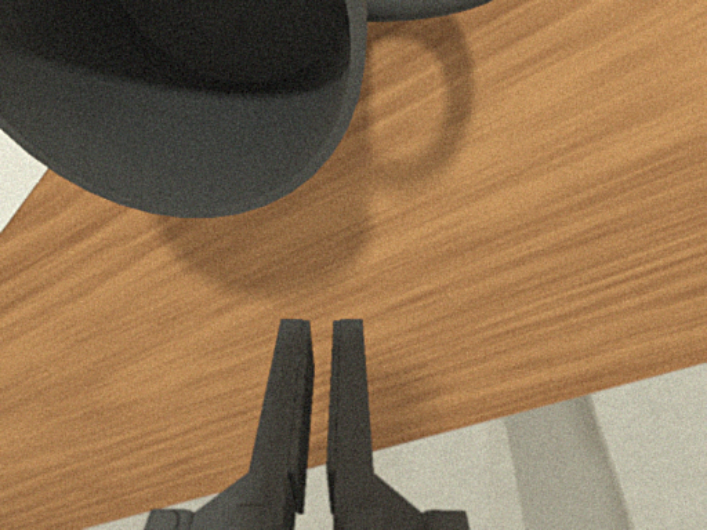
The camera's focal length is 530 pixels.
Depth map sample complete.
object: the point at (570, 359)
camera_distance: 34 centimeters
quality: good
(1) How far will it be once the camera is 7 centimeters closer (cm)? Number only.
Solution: 27
